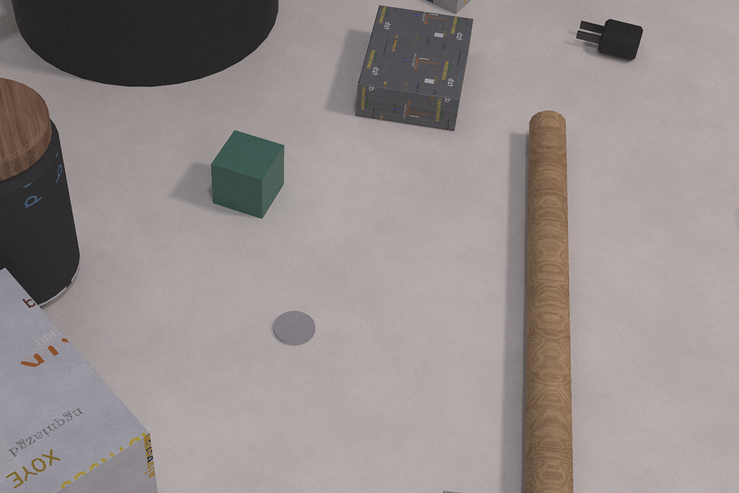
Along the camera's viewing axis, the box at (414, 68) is 82.8 cm out.
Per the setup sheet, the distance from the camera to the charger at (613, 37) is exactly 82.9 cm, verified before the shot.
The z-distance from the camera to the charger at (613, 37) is 82.9 cm.
